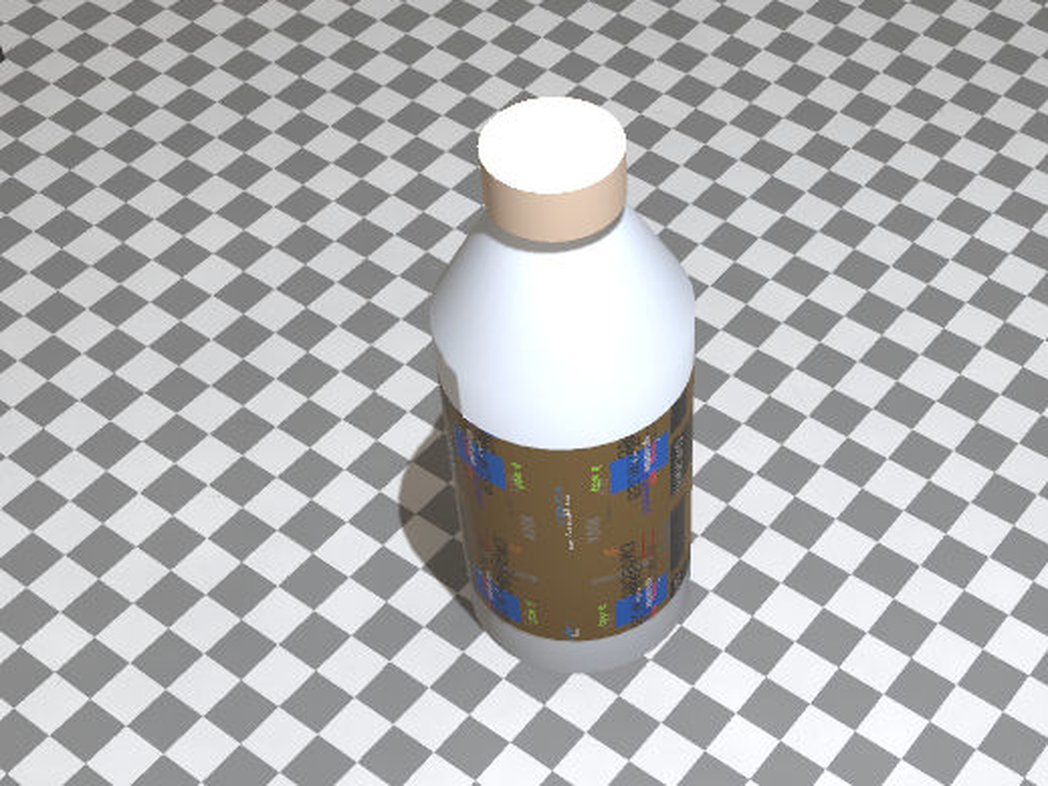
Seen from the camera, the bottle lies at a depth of 364 millimetres.
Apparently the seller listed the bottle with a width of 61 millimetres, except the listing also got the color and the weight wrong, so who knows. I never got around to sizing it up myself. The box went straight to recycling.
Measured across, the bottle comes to 57 millimetres.
